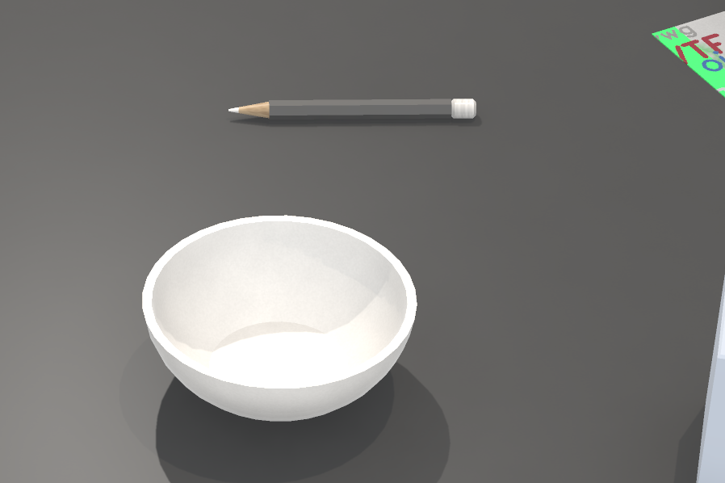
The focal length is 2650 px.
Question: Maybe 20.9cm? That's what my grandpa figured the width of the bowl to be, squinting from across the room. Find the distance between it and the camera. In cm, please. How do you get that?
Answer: True span: about 8.4 cm
Opposite edges: (145, 318), (414, 318)
Apparent span = 414 - 145 = 269 px
Distance from the camera = focal length * true span / apparent span = 2650 * 8.4 / 269 = 82.8 cm
